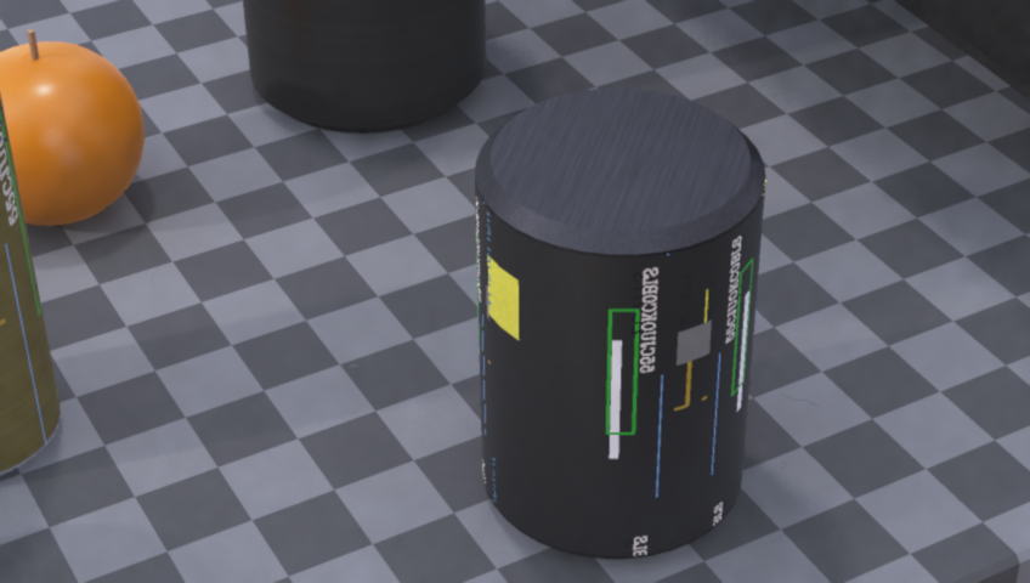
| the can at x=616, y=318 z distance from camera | 495 millimetres |
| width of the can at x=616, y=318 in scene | 72 millimetres |
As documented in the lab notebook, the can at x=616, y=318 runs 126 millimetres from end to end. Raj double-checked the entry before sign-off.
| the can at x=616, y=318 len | 126 millimetres |
